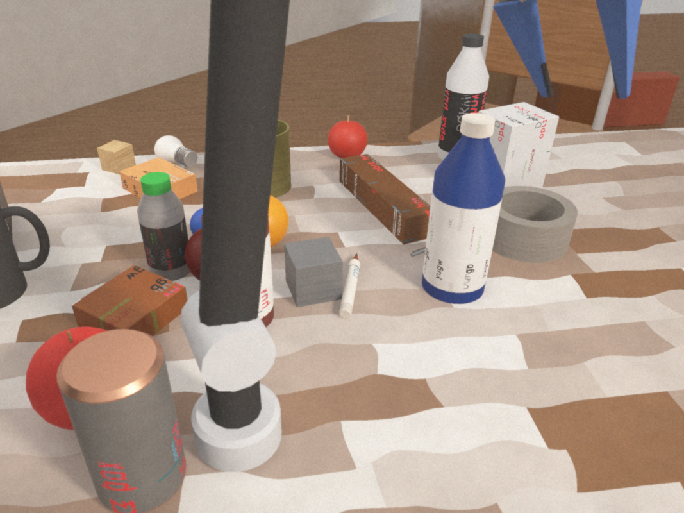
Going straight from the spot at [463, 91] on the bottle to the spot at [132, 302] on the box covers 56.4 centimeters.
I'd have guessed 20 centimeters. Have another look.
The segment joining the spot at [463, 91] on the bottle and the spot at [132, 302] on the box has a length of 56.4 centimeters.
